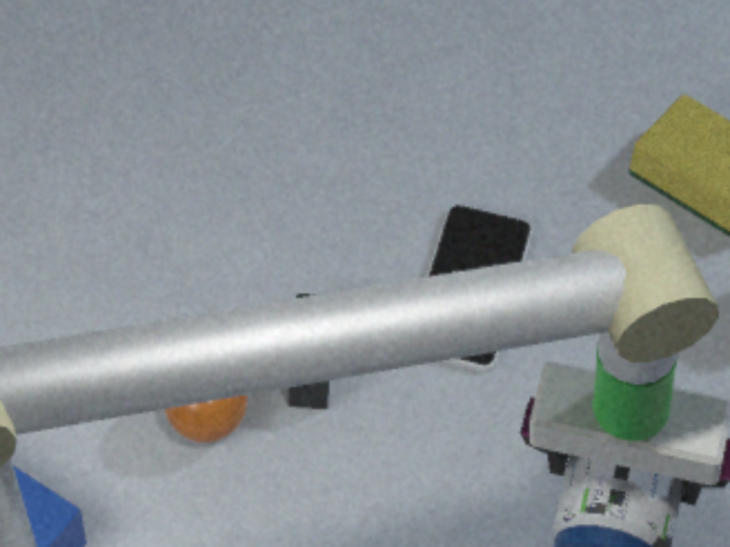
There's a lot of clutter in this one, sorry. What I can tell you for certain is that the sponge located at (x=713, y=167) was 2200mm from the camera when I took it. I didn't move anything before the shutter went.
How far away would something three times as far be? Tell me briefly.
Going by the figure you gave, it's 6600mm.
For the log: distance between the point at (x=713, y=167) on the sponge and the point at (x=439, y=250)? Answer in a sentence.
Going straight from the point at (x=713, y=167) on the sponge to the point at (x=439, y=250) covers 314mm.
